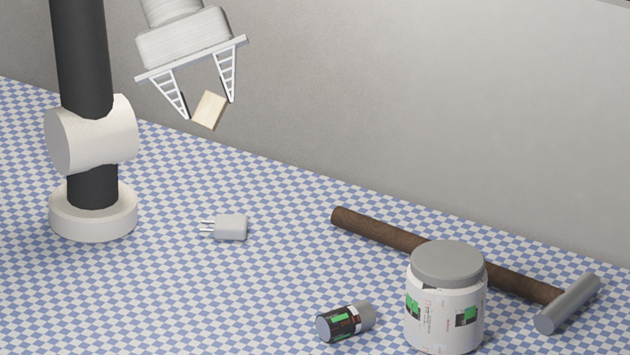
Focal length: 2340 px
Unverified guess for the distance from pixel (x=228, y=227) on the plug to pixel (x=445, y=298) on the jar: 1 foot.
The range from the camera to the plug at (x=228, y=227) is 9.1 feet.
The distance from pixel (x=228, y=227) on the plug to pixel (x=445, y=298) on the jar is 1.1 feet.
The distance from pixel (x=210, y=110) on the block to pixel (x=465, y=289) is 1.2 feet.
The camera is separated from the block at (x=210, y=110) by 7.9 feet.
